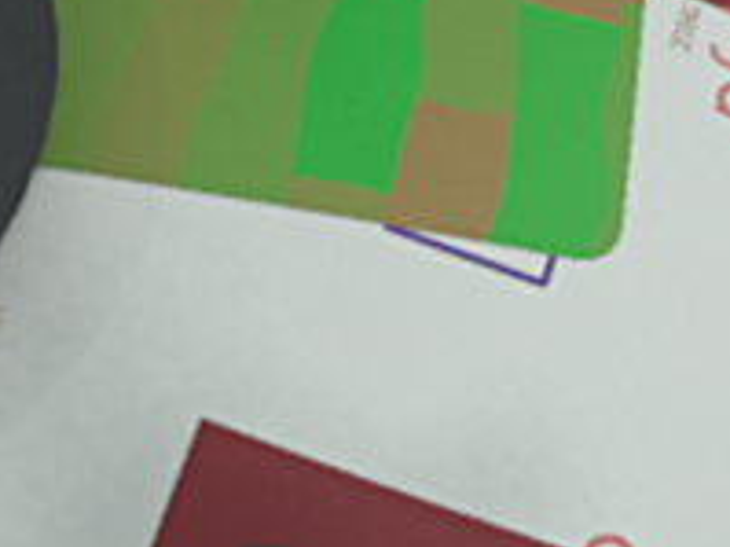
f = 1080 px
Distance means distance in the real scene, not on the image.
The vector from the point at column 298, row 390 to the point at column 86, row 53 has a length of 14.2 cm.
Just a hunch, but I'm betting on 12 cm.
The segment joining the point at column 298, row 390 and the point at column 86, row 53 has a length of 14.2 cm.
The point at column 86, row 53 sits 36.5 cm from the camera.
